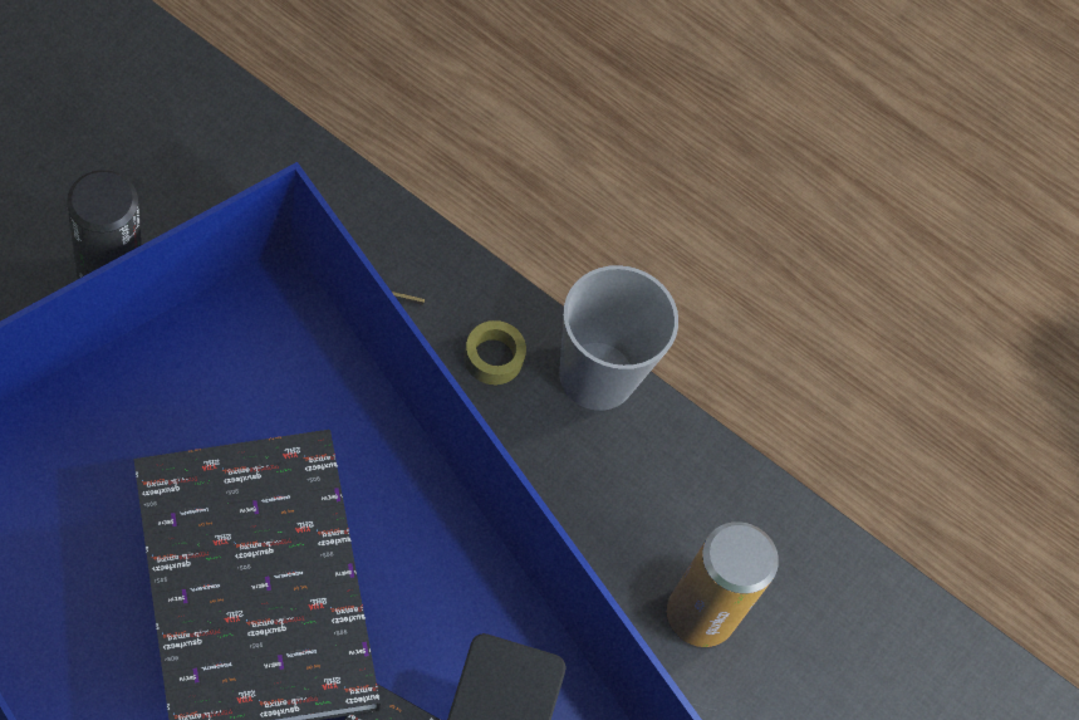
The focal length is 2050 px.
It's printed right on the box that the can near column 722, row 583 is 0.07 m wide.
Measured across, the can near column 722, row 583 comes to 0.07 m.
